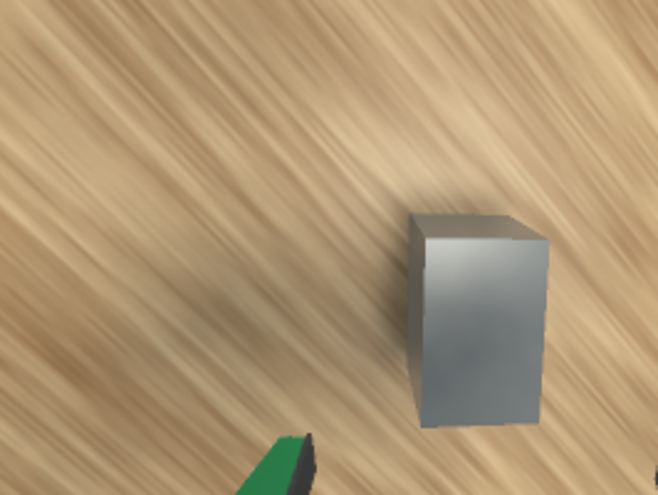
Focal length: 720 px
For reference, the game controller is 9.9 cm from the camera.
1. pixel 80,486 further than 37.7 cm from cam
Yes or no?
no
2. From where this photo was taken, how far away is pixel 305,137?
28.5 cm
